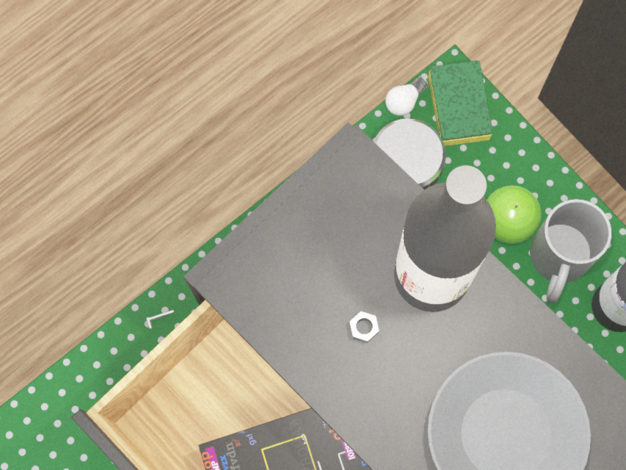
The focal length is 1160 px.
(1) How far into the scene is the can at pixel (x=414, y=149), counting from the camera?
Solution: 1321mm.
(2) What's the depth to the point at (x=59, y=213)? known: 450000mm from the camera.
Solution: About 2073mm, going by the photo. Is 450000mm a typo?
